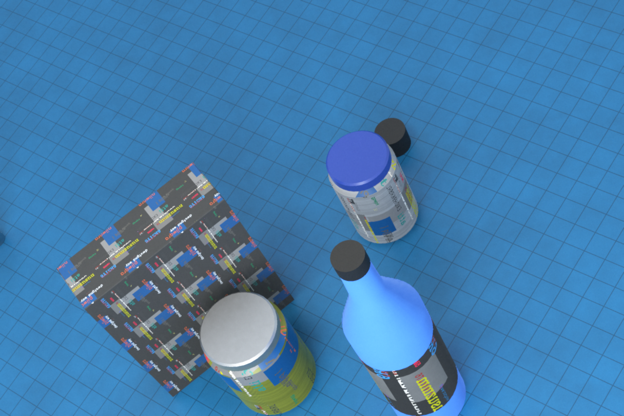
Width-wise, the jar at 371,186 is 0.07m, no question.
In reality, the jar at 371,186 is 0.07m wide.
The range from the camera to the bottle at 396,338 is 1.11m.
